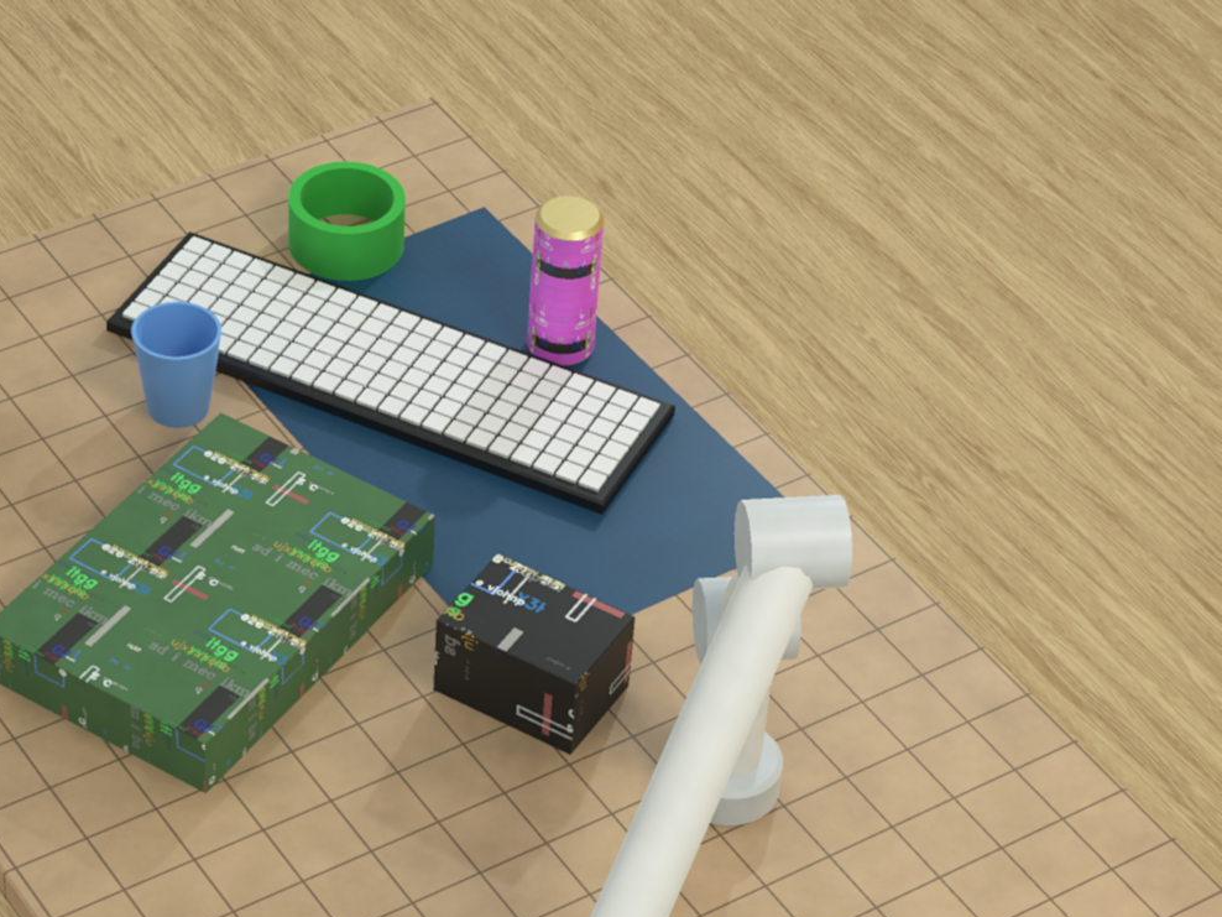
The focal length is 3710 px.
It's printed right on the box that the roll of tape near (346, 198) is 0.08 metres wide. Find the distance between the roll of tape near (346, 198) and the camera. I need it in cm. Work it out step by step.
Real span ≈ 8.0 cm (your figure)
Edge pixels: (288, 220), (403, 220)
Apparent span = 403 − 288 = 115 px
Distance = focal length × real span / apparent span = 3710 × 8.0 / 115 = 258.1 cm
